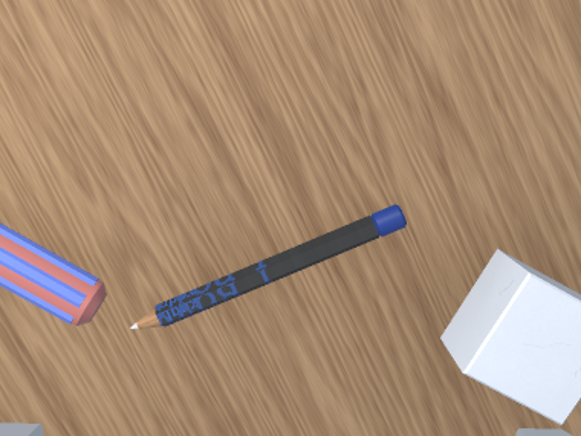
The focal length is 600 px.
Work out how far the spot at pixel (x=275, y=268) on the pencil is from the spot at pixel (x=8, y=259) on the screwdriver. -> Roughly 3.6 in in a straight line.
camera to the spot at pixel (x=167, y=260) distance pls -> About 8.7 in.
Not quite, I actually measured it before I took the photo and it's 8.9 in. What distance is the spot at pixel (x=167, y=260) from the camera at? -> 8.9 in from the camera.
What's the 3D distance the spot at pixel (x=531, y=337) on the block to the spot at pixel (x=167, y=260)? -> 5.1 in
